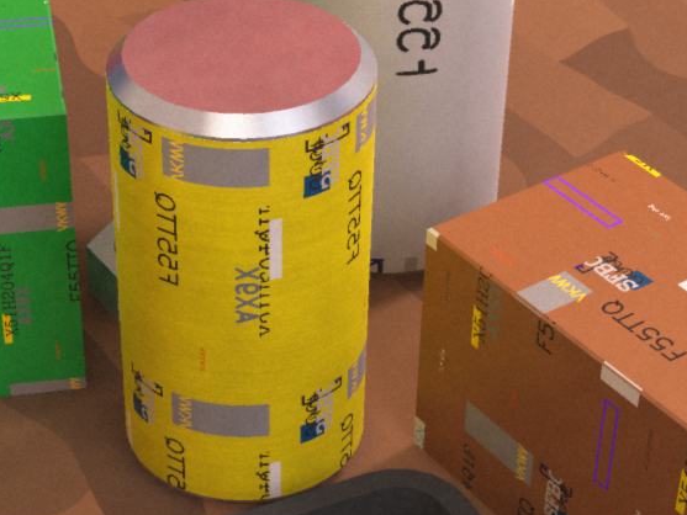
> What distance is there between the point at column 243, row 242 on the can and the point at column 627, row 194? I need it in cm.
11 cm
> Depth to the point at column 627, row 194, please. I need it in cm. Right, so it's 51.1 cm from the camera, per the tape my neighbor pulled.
51.1 cm
